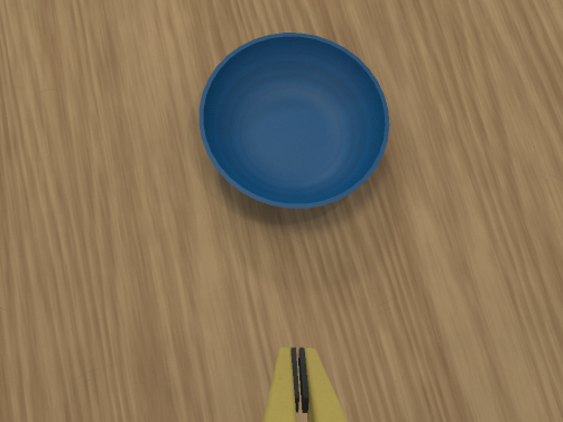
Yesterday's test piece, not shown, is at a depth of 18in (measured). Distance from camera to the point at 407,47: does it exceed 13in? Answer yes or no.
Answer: Yes
